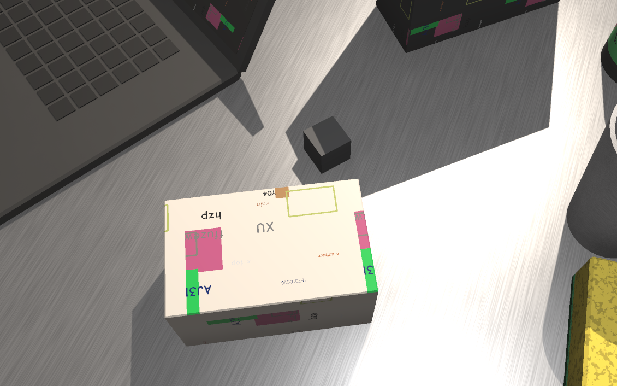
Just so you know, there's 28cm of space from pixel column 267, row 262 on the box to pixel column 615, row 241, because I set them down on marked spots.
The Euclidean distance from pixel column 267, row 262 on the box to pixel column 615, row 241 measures 28cm.
